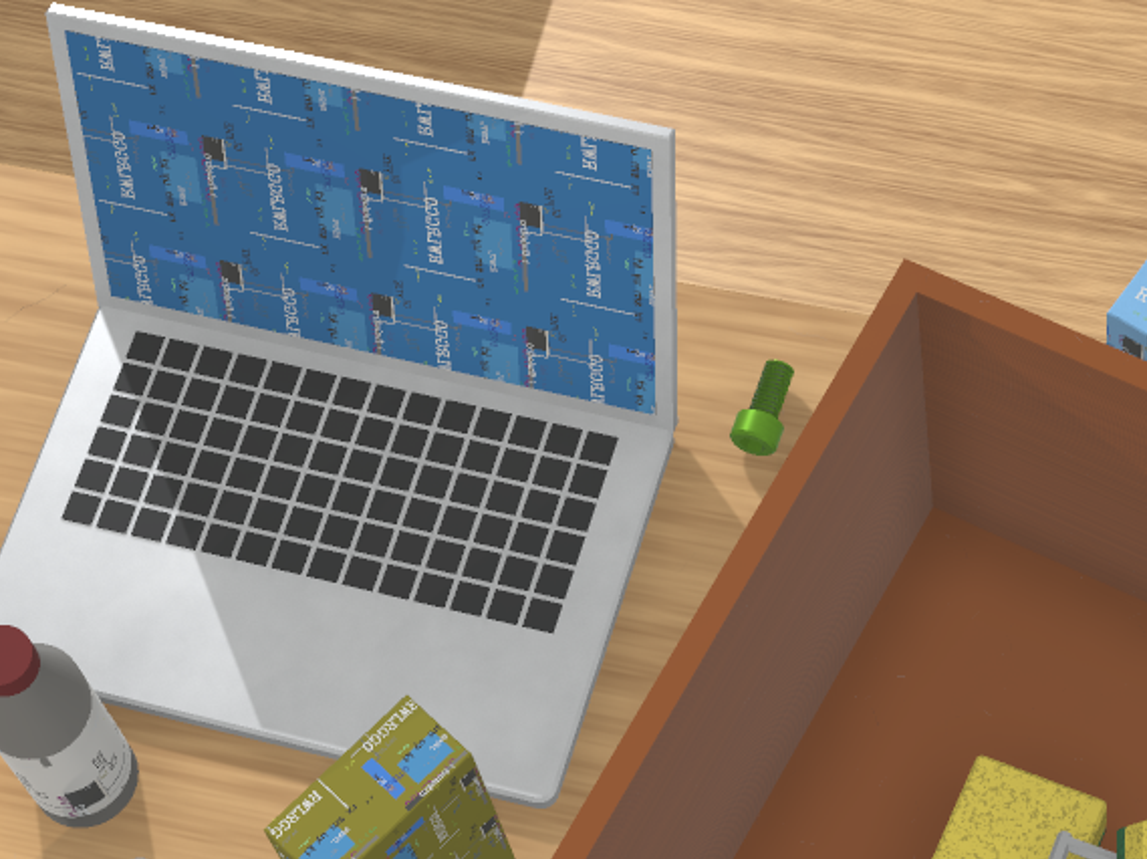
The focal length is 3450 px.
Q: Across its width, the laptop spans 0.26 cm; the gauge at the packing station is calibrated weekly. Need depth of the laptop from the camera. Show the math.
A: 0.26 cm can't be right, so I'll go by the picture.
True size ≈ 31.4 cm
Opposite edges: (77, 361), (660, 479)
Size in pixels = √((660 - 77)² + (479 - 361)²) = 595 px
Distance = focal length × true size / size in pixels = 3450 × 31.4 / 595 = 182.1 cm
